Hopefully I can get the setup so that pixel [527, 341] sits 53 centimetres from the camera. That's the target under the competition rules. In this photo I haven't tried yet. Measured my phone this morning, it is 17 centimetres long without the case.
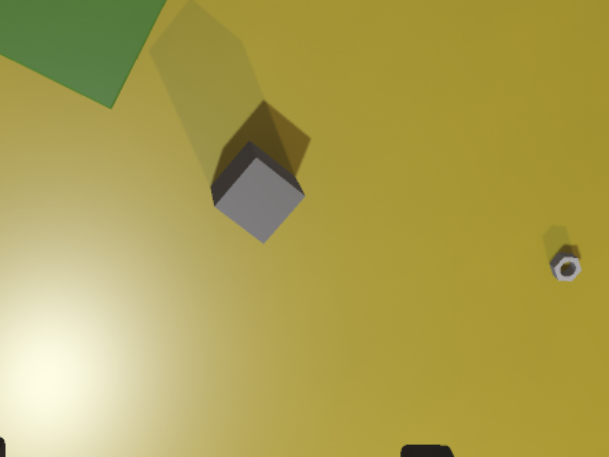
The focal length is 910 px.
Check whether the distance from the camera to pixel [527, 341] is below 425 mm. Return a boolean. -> True
